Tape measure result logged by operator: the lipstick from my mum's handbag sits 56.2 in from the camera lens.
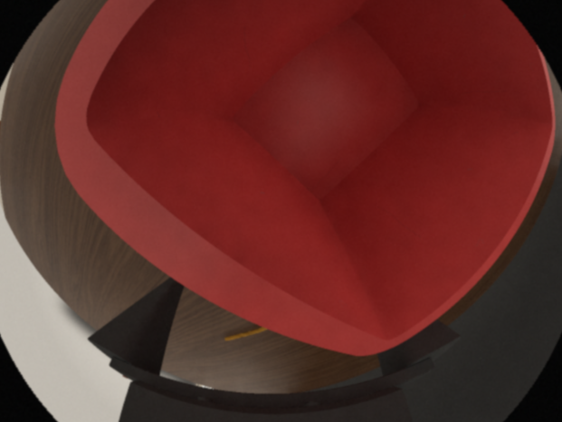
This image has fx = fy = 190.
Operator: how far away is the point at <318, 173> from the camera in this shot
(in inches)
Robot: 3.8
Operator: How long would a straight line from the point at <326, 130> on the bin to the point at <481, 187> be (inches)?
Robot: 2.8
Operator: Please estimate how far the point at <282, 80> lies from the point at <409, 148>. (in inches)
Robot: 2.6
